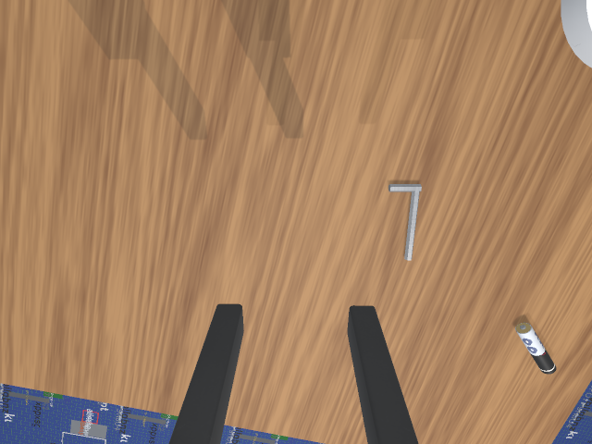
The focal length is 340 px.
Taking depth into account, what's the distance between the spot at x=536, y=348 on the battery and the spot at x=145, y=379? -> 286 mm.
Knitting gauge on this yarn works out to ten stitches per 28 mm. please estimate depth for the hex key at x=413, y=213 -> 219 mm.
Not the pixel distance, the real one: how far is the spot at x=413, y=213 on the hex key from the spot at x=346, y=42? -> 109 mm.
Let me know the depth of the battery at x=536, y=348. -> 244 mm.
